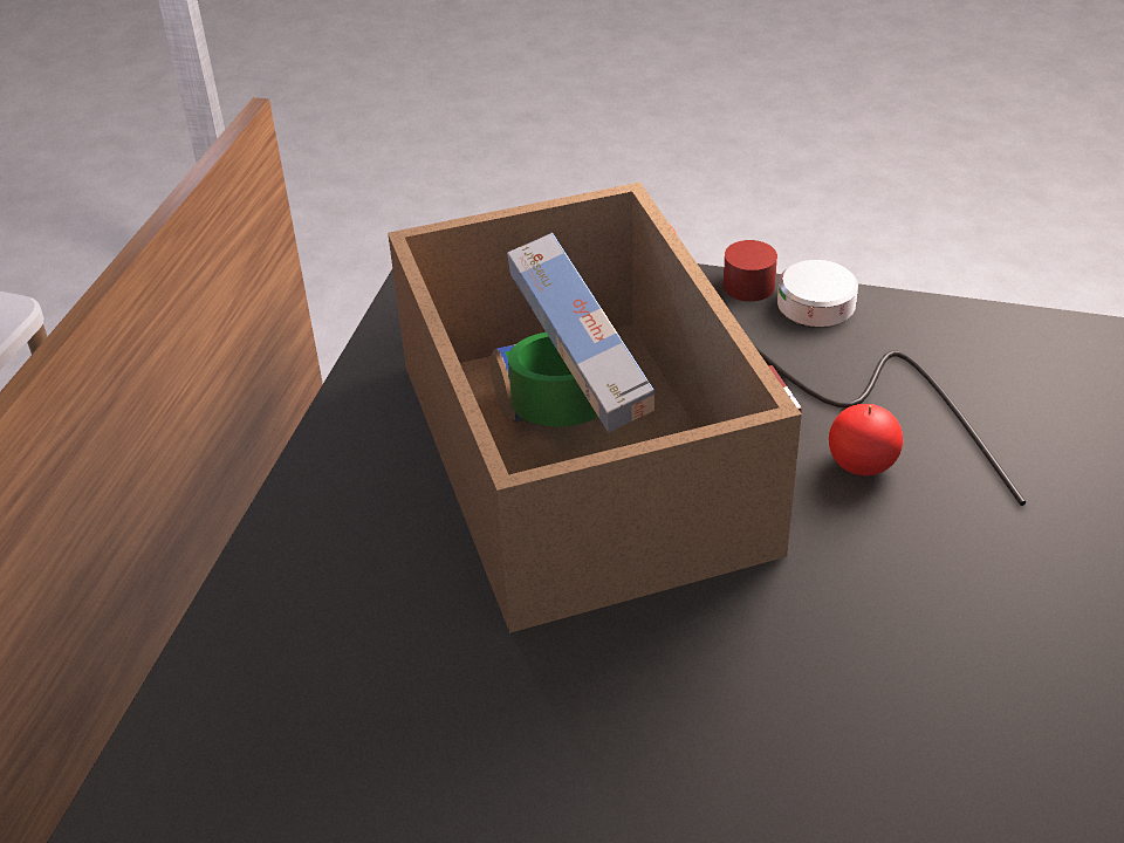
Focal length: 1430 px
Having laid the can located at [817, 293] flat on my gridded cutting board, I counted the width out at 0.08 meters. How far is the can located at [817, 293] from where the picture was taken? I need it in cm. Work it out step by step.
Actual span ≈ 8.0 cm (your figure)
Edge pixels: (778, 293), (856, 293)
Apparent span = 856 - 778 = 78 px
Depth = focal length * actual span / apparent span = 1430 * 8.0 / 78 = 146.7 cm
